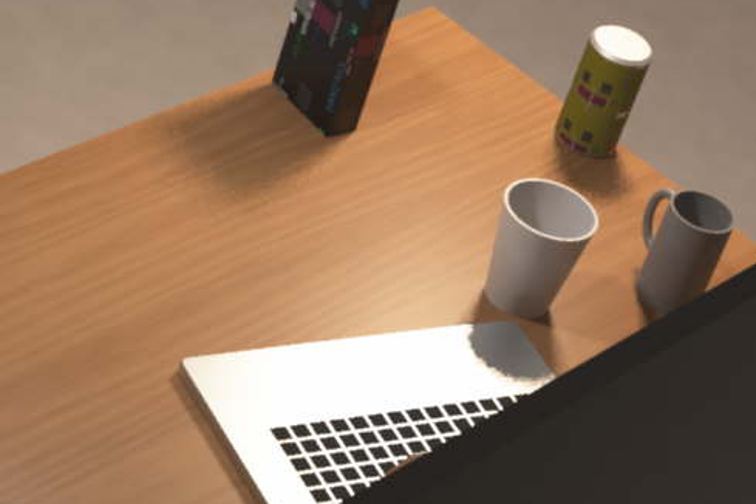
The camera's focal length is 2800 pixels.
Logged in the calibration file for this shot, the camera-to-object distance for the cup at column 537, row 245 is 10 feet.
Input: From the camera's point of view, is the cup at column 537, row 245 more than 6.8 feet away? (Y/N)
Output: Y
